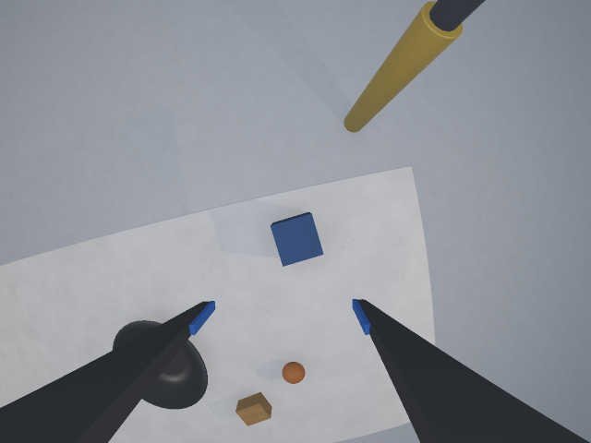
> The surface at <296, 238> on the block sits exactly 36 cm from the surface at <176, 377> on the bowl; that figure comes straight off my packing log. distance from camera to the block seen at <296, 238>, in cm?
41.4 cm
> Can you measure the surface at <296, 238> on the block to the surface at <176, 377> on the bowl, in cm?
36 cm
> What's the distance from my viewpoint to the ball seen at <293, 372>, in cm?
45.4 cm
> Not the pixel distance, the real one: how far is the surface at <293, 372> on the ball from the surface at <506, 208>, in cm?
148.3 cm
